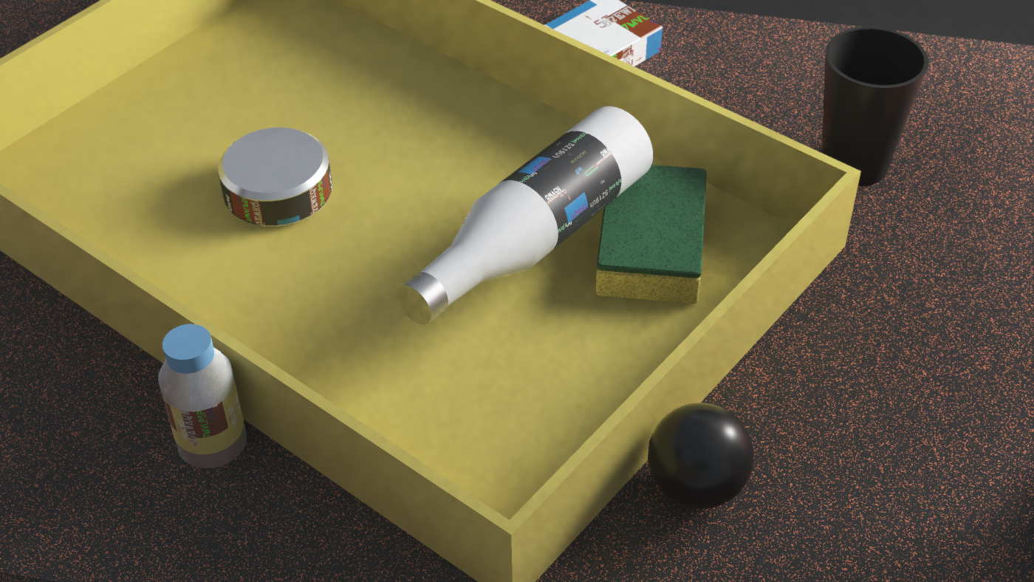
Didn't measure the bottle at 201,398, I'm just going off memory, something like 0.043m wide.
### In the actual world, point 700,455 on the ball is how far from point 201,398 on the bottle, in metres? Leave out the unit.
0.312

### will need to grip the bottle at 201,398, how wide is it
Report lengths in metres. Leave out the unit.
0.045

